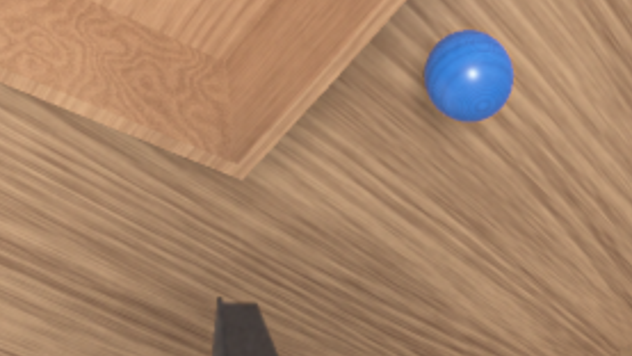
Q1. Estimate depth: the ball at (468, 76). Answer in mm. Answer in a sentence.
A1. The z-distance from the camera to the ball at (468, 76) is 306mm.

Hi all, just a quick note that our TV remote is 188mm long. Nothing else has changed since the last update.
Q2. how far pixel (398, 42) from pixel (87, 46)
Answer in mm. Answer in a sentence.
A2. From pixel (398, 42) to pixel (87, 46) it is 137mm.

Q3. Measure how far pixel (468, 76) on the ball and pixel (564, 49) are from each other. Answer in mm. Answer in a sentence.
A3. As the crow flies, pixel (468, 76) on the ball to pixel (564, 49) is 76mm.

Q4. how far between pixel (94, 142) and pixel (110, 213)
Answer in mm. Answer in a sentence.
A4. In the real scene, pixel (94, 142) and pixel (110, 213) are separated by 52mm, point to point.

